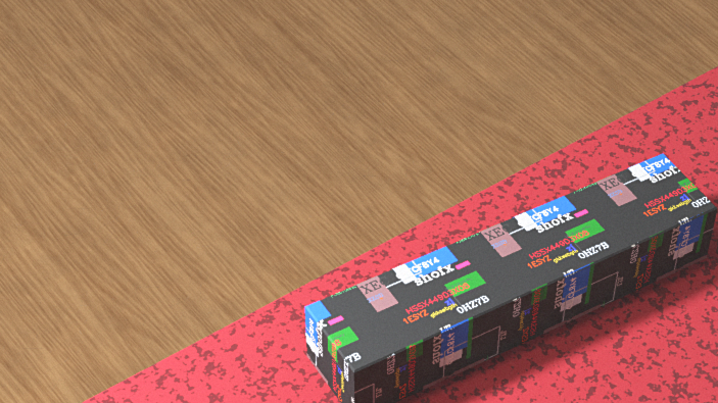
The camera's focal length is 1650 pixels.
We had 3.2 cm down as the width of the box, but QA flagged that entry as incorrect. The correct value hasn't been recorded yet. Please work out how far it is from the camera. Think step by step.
Physical size ≈ 5.4 cm
Edges: (487, 228), (537, 335)
Apparent size = √((537 - 487)² + (335 - 228)²) = 118 px
Depth = focal length · physical size / apparent size = 1650 · 5.4 / 118 = 75.5 cm
